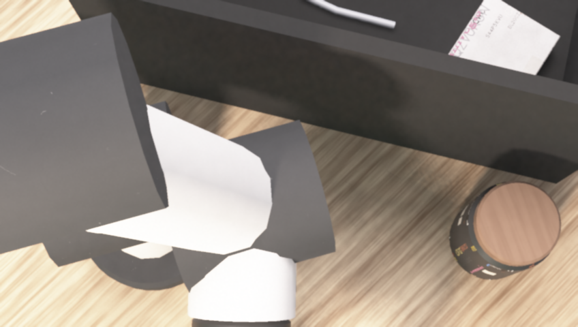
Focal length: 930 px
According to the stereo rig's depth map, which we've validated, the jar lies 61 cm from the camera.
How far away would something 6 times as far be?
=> Going by the figure you gave, it's 366 cm.
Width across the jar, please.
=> 6 cm wide.
